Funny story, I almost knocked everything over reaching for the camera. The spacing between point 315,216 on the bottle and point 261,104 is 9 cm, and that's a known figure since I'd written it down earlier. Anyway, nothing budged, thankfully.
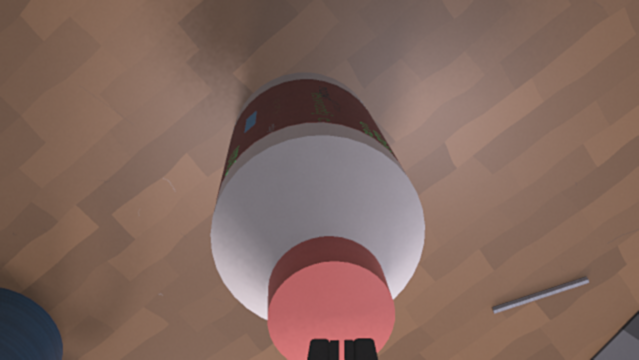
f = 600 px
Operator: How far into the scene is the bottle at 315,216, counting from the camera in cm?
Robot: 16.5
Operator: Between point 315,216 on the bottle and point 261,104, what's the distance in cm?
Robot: 9
